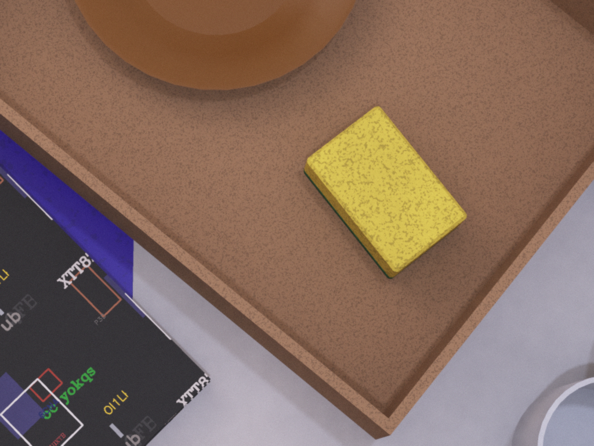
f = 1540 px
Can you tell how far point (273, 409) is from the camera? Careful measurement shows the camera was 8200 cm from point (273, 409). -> I think there's been a mix-up: it looks like 94.7 cm, not 8200 cm.
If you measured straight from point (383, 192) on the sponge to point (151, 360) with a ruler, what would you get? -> 17.4 cm
